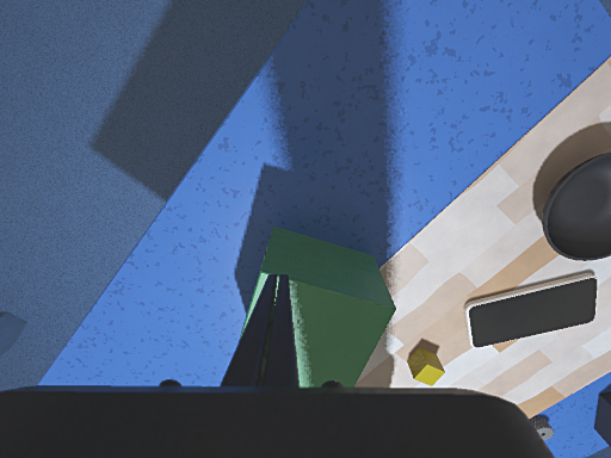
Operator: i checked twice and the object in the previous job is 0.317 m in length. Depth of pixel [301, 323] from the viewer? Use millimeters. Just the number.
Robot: 243
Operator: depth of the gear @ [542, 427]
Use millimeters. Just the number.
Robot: 410
